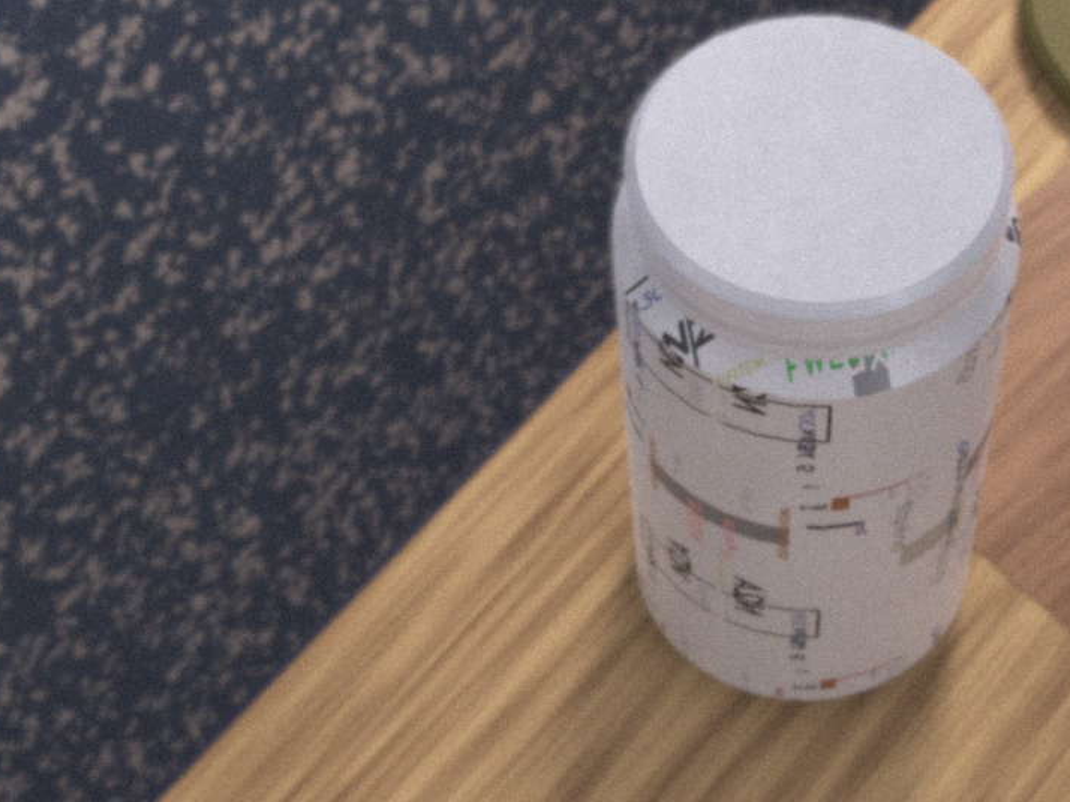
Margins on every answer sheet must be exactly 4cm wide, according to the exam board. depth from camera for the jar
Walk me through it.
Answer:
Physical size ≈ 6.4 cm
Opposite edges: (621, 358), (1001, 358)
Apparent size = 1001 − 621 = 380 px
Focal length ≈ 2340 px
Depth = focal length × physical size / apparent size = 2340 × 6.4 / 380 = 39.4 cm
